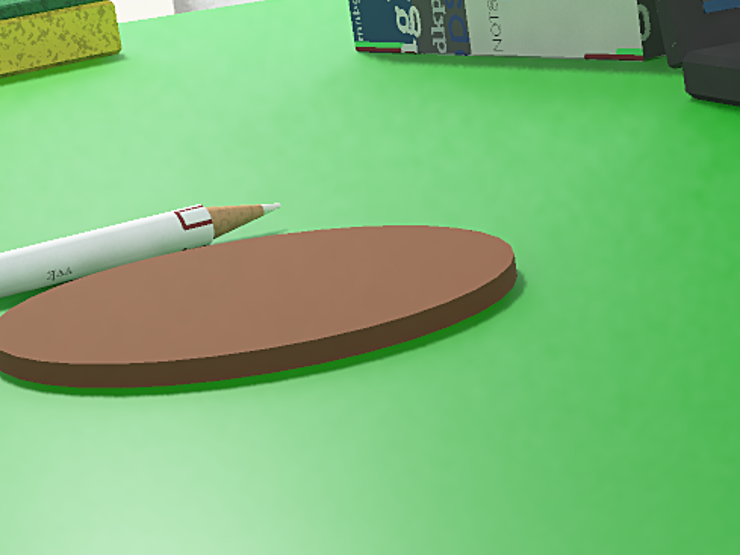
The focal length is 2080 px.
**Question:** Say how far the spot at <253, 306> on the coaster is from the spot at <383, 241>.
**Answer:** approximately 5 cm

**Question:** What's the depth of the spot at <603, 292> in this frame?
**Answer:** approximately 34 cm

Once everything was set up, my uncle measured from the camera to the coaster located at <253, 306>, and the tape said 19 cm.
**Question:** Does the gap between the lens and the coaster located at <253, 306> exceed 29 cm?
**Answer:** no

